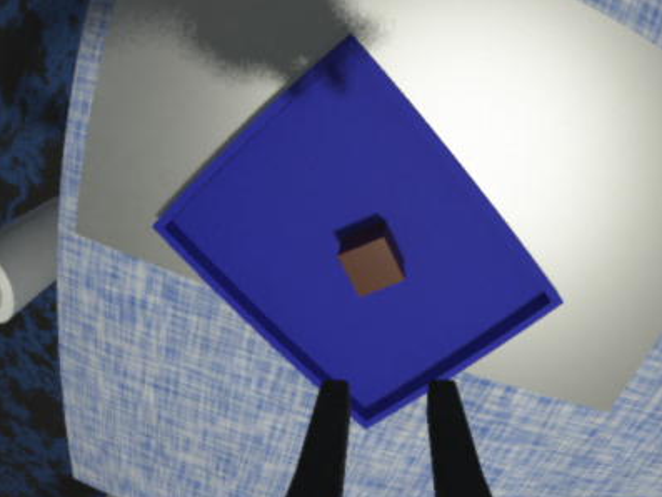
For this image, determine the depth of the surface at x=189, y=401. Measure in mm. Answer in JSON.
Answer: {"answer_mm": 489}
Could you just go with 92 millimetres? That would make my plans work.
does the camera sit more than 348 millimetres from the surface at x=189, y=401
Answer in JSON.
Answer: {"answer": true}
